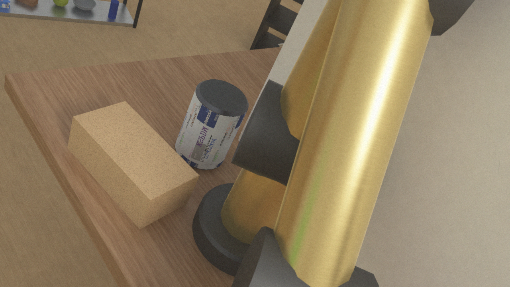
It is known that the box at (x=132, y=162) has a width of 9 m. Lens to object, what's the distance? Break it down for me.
9 m can't be right, so I'll go by the picture.
Actual span ≈ 9.3 cm
Edge pixels: (101, 185), (158, 134)
Apparent span = √((158 - 101)² + (185 - 134)²) = 76 px
Focal length ≈ 490 px
Distance = focal length · actual span / apparent span = 490 · 9.3 / 76 = 60.0 cm
